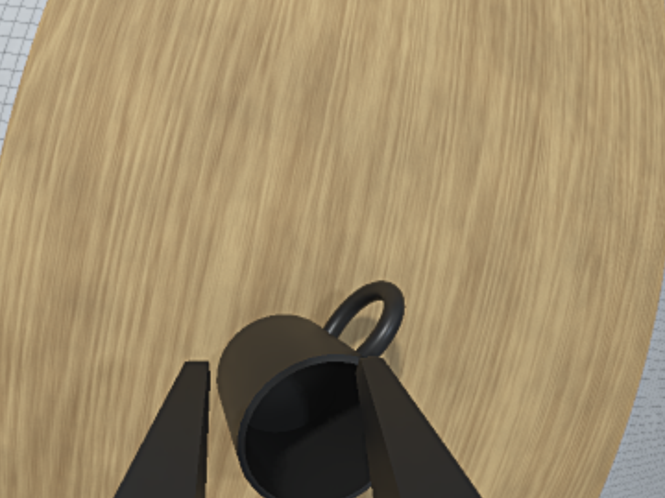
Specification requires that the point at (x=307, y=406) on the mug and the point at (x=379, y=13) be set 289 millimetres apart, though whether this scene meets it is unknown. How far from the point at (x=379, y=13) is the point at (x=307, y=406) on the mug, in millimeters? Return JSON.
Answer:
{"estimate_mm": 243}
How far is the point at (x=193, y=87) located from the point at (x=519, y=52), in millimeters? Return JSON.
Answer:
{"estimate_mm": 235}
